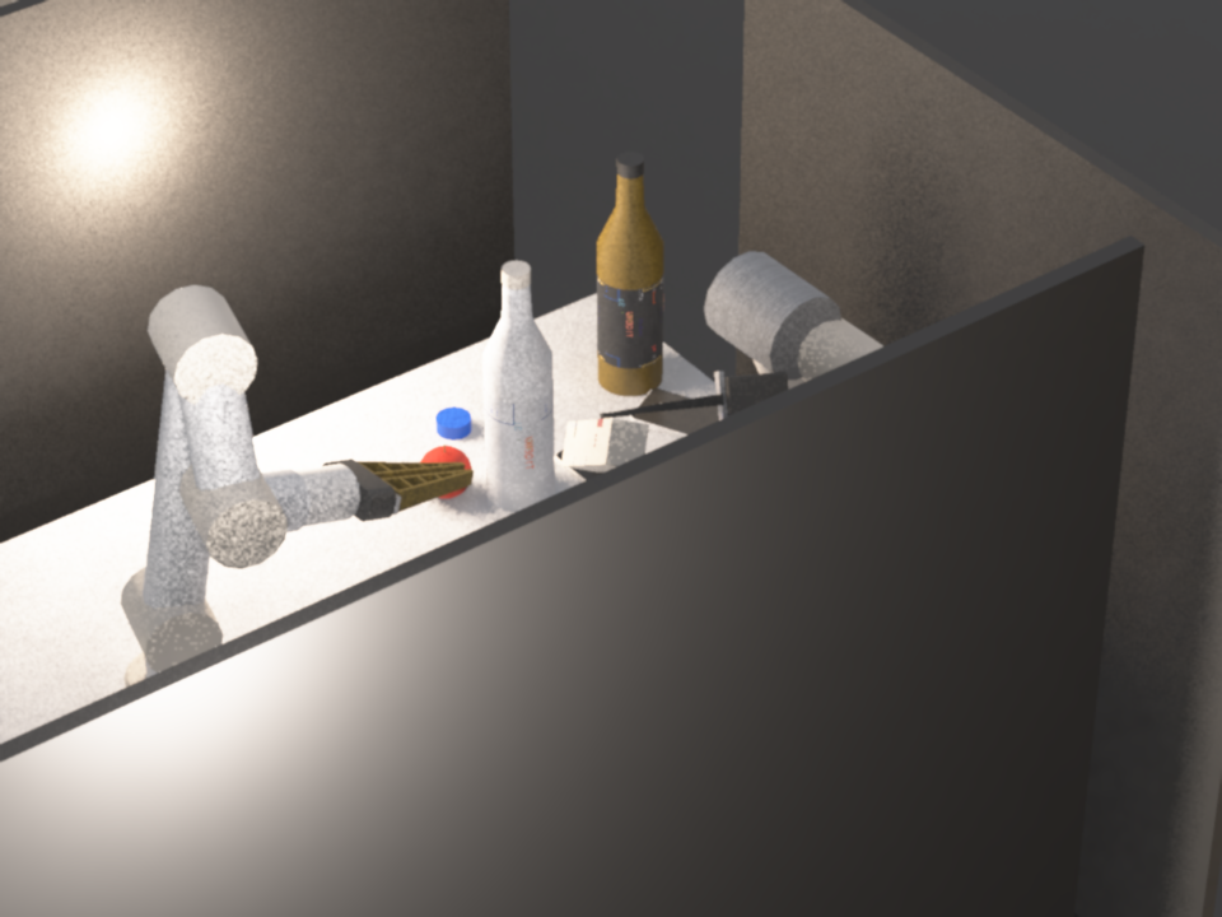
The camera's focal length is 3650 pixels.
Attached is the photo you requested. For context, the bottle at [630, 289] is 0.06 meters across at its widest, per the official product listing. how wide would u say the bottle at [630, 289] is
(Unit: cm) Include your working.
True span ≈ 6.0 cm (as stated)
So the width is 6.0 cm.
